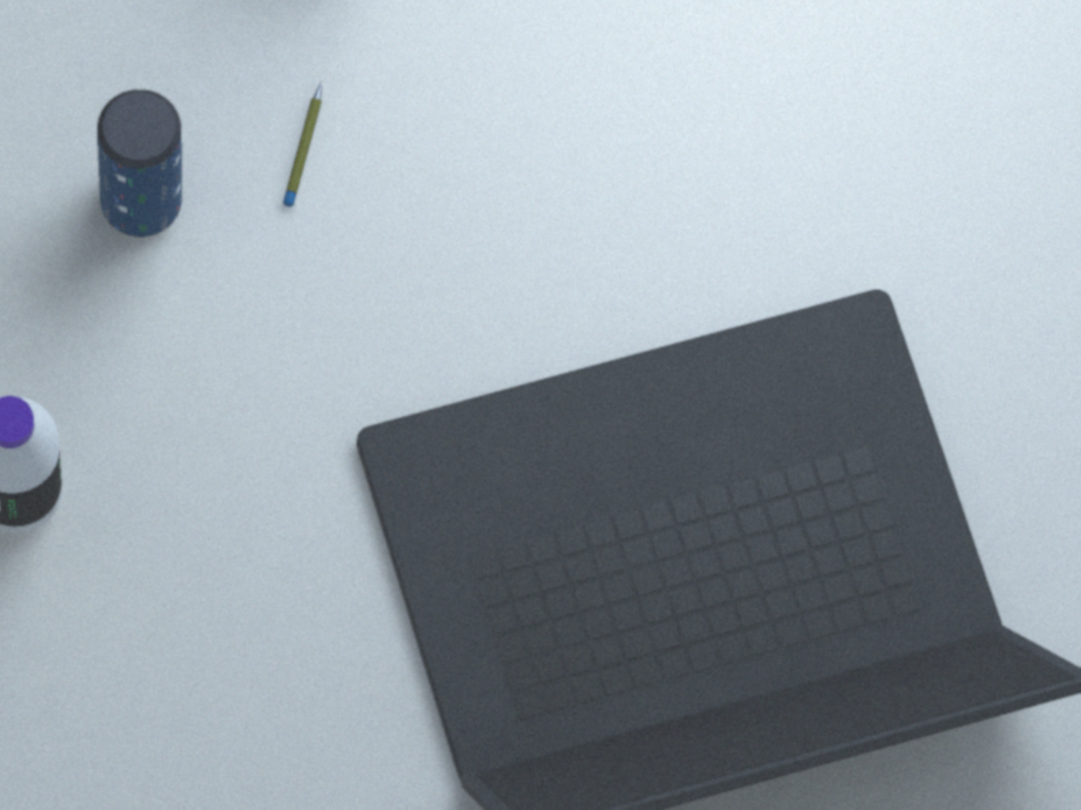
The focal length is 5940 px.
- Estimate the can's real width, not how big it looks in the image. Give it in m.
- Maybe 0.05m.
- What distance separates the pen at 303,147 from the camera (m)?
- Approximately 3.83m.
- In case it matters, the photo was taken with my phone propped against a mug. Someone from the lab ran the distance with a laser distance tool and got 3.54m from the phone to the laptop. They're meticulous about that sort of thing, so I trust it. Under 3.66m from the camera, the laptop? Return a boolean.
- True
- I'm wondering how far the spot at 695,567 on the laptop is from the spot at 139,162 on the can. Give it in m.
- I get 0.41m.
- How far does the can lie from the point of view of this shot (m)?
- That's 3.5m.
